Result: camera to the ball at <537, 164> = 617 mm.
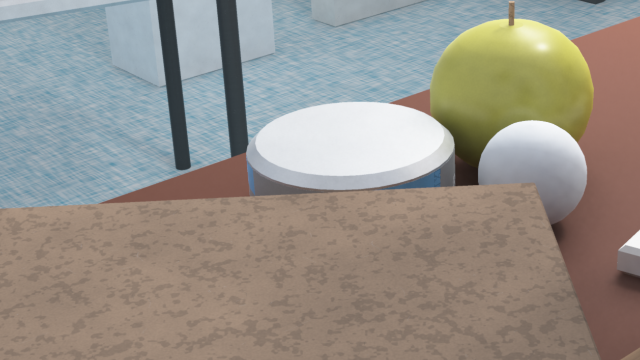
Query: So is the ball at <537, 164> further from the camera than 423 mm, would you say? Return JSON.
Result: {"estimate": true}
